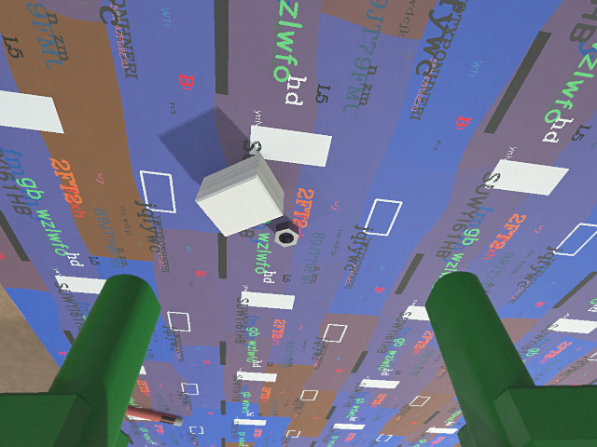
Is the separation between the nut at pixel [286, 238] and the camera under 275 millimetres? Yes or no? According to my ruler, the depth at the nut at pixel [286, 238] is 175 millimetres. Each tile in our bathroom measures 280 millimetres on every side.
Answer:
Yes.
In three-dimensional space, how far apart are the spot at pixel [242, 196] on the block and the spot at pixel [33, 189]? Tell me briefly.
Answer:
Straight line: 107 millimetres.
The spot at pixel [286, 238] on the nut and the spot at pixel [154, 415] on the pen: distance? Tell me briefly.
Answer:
285 millimetres
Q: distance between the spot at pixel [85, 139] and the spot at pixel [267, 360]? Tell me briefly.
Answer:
Straight line: 210 millimetres.
